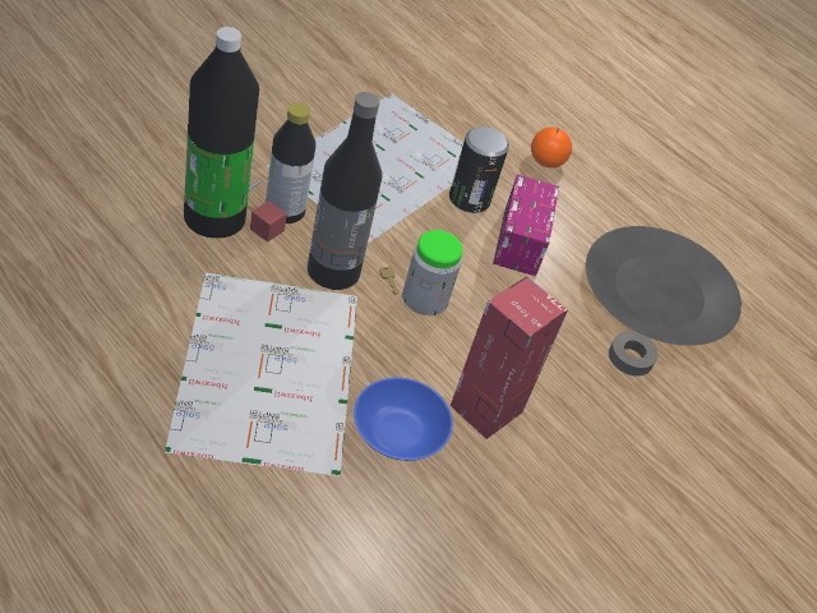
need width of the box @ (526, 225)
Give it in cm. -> 7 centimeters
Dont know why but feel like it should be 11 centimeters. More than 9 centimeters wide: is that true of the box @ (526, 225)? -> no
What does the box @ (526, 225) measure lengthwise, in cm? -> 14 centimeters
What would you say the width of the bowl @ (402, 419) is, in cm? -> 12 centimeters
